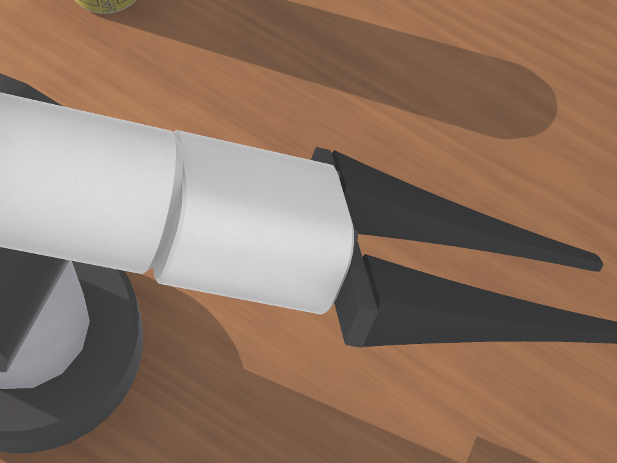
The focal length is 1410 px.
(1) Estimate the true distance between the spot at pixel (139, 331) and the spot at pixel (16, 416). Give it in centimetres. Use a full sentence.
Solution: The 3D distance between the spot at pixel (139, 331) and the spot at pixel (16, 416) comes to 8.7 centimetres.
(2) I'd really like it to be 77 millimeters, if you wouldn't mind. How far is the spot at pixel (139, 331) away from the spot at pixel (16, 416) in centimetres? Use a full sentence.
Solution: As the crow flies, the spot at pixel (139, 331) to the spot at pixel (16, 416) is 8.7 centimetres.
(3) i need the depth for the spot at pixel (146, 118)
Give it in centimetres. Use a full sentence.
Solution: In camera coordinates, the spot at pixel (146, 118) has a depth of 93 centimetres.
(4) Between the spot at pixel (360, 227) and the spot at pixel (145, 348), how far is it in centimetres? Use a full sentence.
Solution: The 3D distance between the spot at pixel (145, 348) and the spot at pixel (360, 227) comes to 41.8 centimetres.
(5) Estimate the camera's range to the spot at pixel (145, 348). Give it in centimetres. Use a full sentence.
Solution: The depth of the spot at pixel (145, 348) is 86.2 centimetres.
